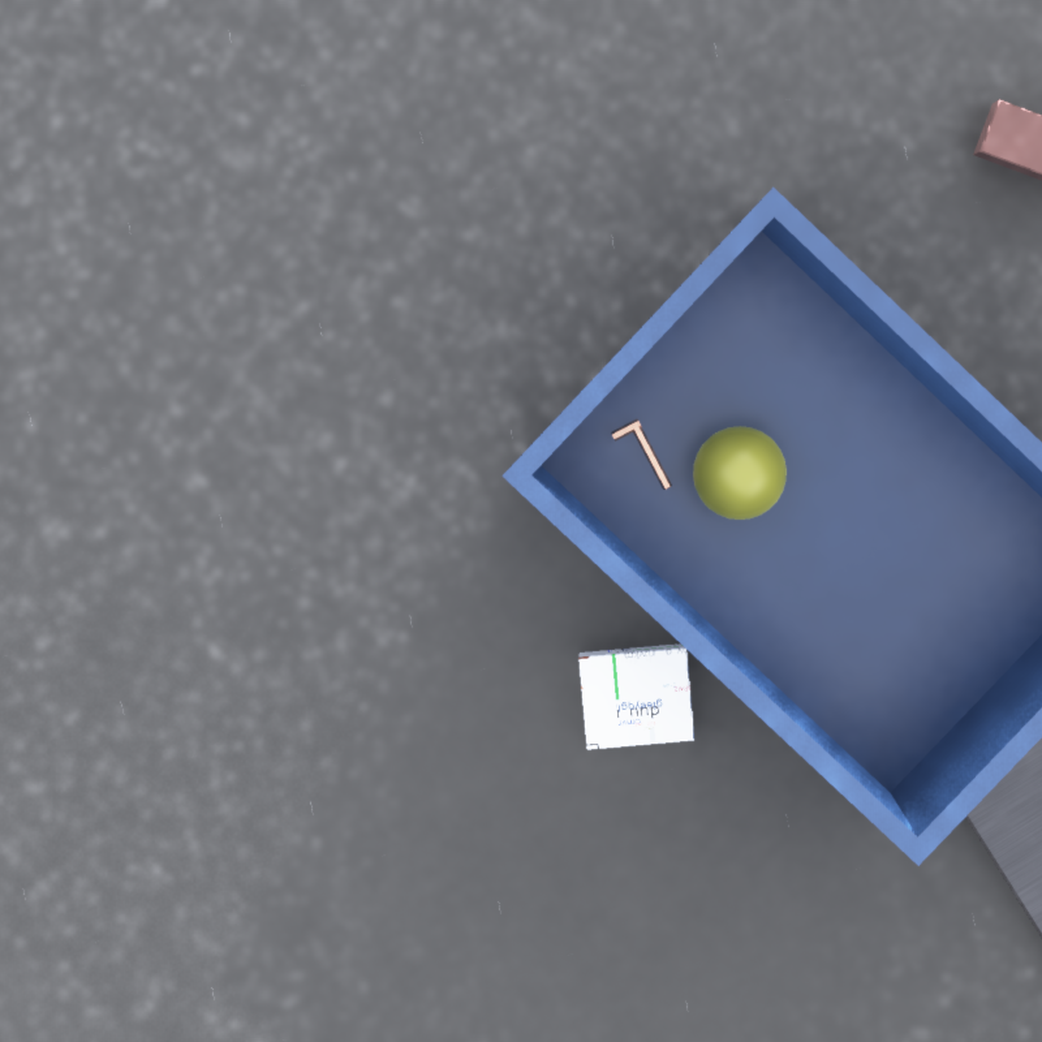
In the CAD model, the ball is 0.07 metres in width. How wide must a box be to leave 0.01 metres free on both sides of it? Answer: 0.09 metres
